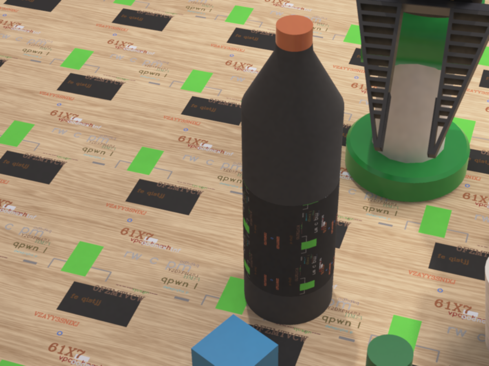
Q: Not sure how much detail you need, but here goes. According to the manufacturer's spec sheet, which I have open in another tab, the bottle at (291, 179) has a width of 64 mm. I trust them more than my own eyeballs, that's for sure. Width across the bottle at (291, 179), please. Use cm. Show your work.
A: Physical span = 6.4 cm (from the question)
So the width is 6.4 cm.
